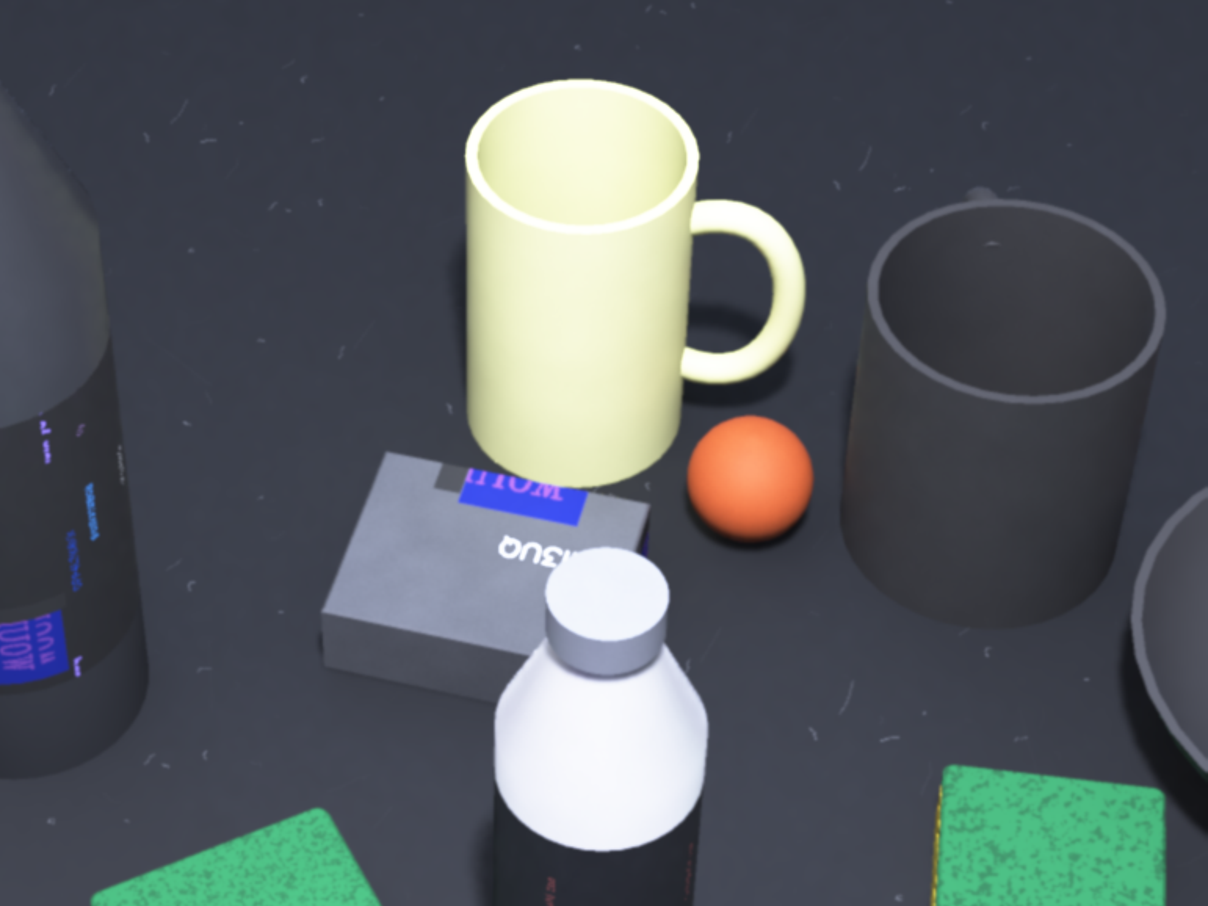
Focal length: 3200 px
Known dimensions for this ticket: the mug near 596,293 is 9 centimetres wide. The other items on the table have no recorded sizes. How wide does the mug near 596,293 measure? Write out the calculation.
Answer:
True span = 9.0 cm (your figure)
Answer: 9.0 cm
